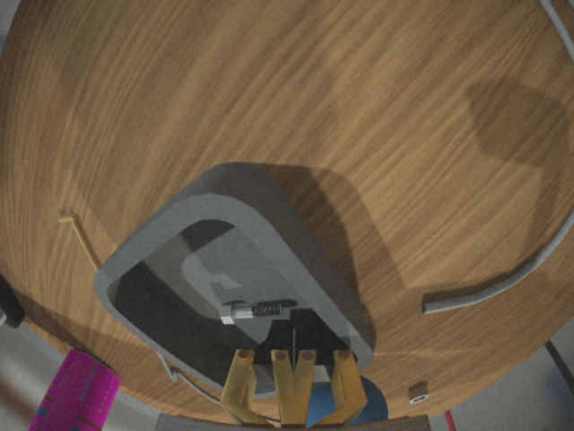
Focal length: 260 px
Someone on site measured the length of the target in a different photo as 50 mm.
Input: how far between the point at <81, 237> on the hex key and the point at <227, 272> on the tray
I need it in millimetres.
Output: 84 mm.
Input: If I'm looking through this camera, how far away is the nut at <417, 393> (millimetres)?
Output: 177 mm.
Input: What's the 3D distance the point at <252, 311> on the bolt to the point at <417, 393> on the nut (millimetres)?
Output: 194 mm.
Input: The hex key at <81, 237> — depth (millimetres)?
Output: 106 mm.
